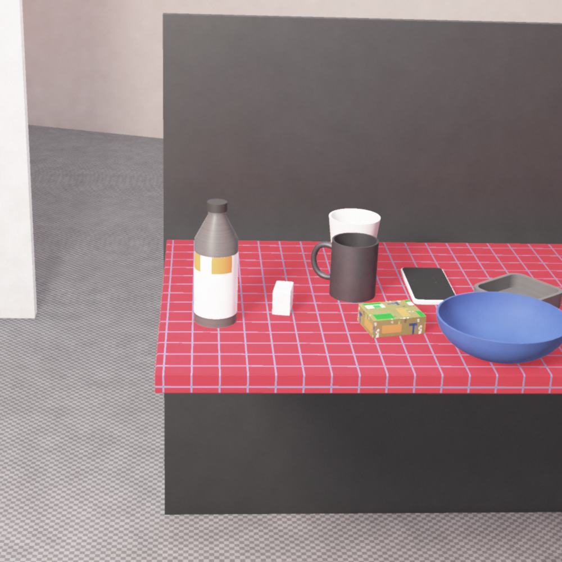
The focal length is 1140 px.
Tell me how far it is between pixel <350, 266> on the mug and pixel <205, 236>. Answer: about 0.26 metres
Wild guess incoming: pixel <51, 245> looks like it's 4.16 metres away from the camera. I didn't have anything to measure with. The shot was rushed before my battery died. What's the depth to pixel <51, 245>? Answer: about 3.95 metres
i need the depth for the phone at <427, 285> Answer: about 1.87 metres
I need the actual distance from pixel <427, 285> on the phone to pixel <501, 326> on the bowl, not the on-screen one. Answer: about 0.19 metres
